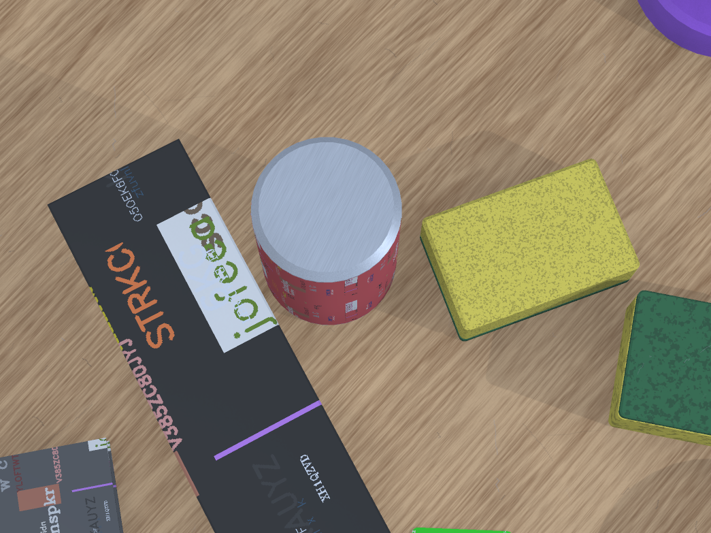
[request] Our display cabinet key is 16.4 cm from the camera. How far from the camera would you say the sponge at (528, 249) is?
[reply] 81.5 cm or so.
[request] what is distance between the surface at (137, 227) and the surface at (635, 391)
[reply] Roughly 32.2 cm in a straight line.
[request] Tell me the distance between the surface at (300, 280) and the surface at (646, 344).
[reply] I get 19.1 cm.
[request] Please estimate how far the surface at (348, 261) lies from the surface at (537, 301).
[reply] I get 12.7 cm.
